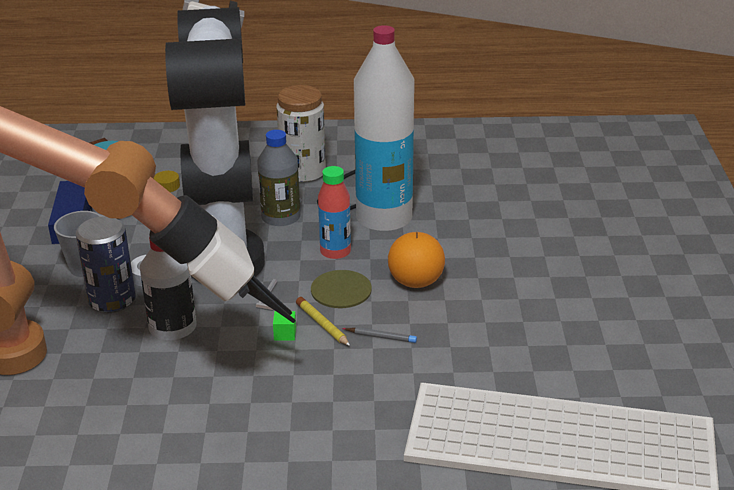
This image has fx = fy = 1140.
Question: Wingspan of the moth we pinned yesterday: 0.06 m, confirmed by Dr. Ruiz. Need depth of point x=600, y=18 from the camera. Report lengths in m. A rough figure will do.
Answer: It's about 4.1 m away.

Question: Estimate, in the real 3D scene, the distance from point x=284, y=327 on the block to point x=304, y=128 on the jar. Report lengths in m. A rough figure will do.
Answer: Just about 0.4 m.

